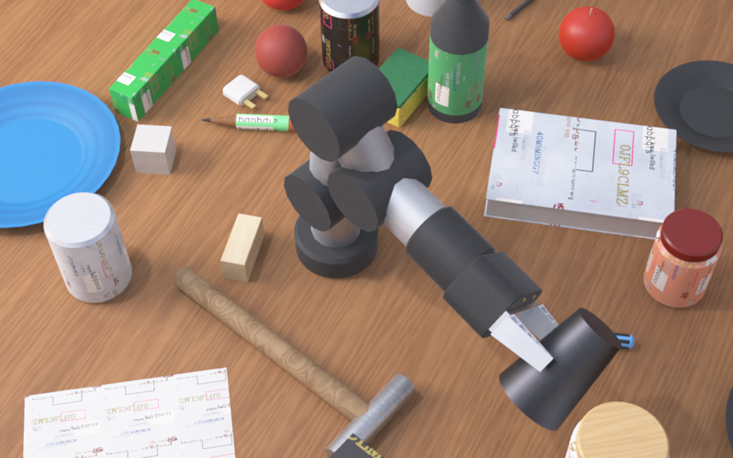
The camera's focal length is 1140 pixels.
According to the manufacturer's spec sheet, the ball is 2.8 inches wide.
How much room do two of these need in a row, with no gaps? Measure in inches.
That would be 5.6 inches.
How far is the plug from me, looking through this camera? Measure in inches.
It's 61.2 inches away.
